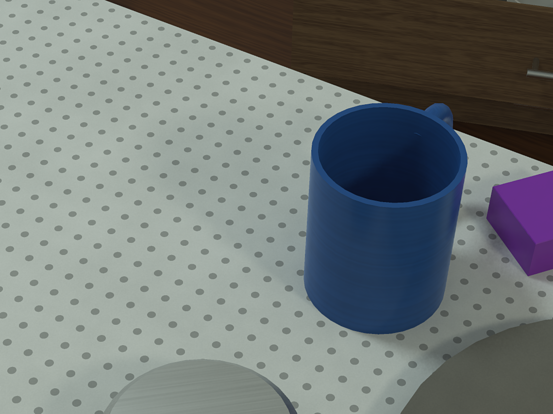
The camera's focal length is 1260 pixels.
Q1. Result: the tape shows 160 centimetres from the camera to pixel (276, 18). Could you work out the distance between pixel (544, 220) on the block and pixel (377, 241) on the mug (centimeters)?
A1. 8 centimetres

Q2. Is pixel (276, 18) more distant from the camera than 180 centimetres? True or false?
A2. false

